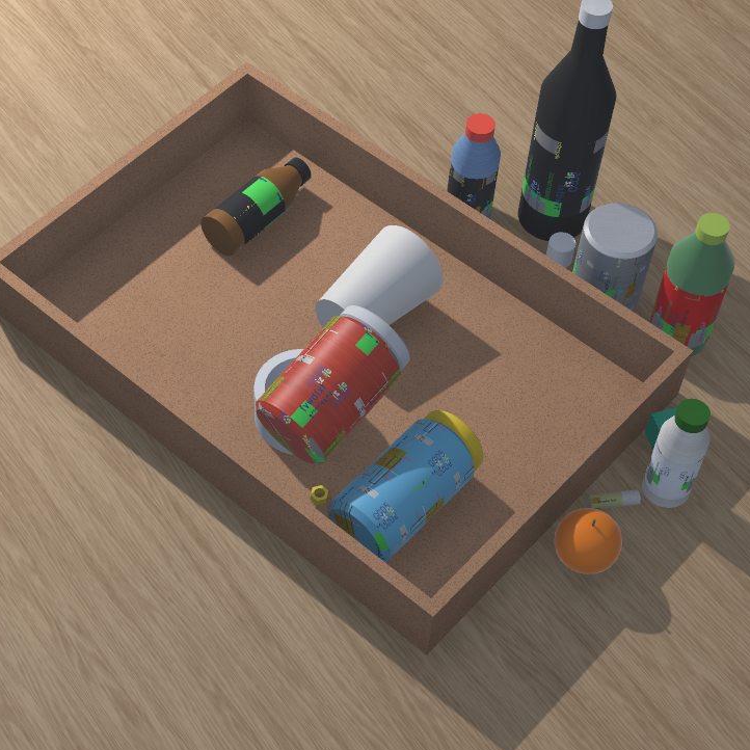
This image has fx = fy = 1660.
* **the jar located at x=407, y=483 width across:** 7 cm
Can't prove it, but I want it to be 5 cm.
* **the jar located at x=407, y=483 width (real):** 7 cm
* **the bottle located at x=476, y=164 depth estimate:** 174 cm
